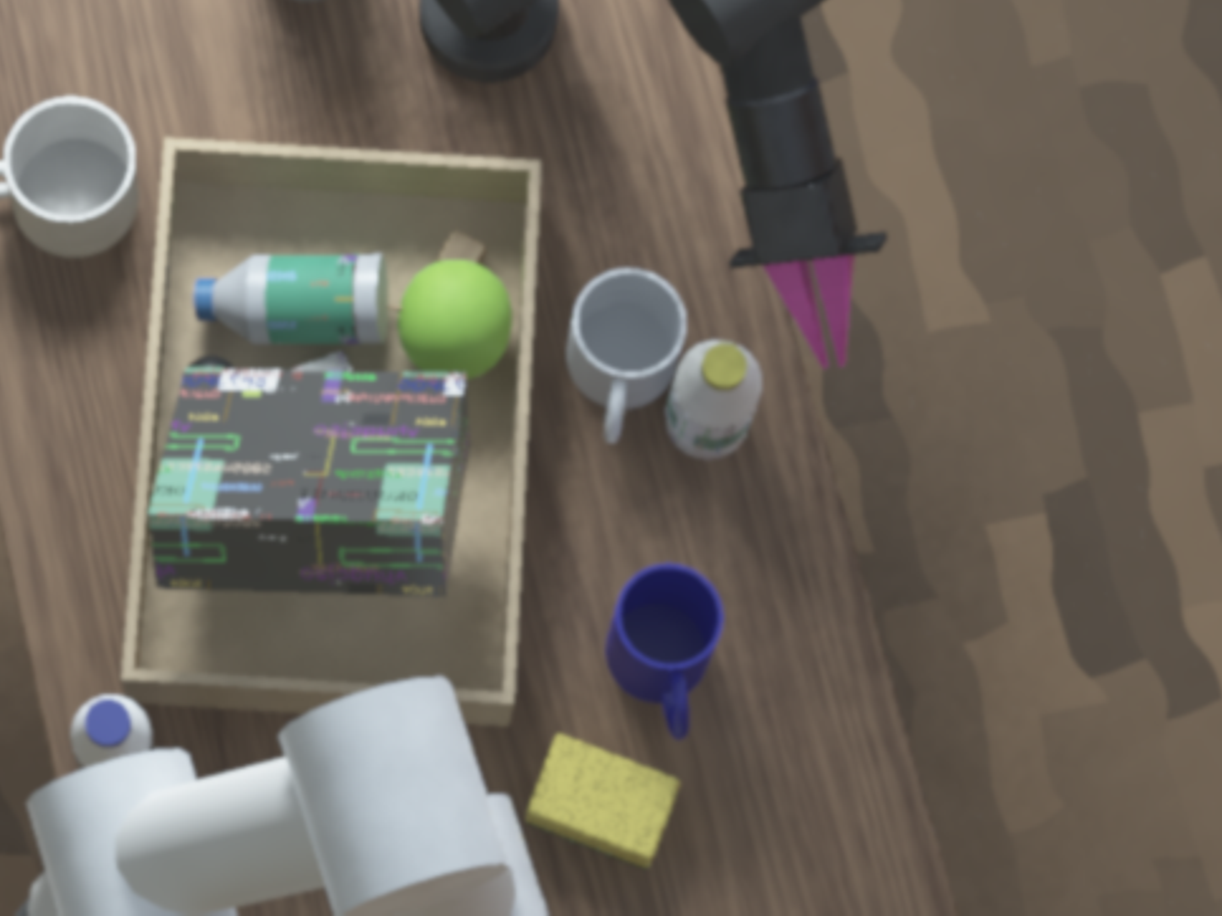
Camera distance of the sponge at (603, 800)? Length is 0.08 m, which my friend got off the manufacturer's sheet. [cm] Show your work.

Physical size ≈ 8.0 cm (from the question)
Endpoints: (540, 777), (663, 824)
Size in pixels = sqrt((663 - 540)^2 + (824 - 777)^2) = 132 px
Focal length ≈ 4330 px
Distance = focal length * physical size / size in pixels = 4330 * 8.0 / 132 = 262.4 cm
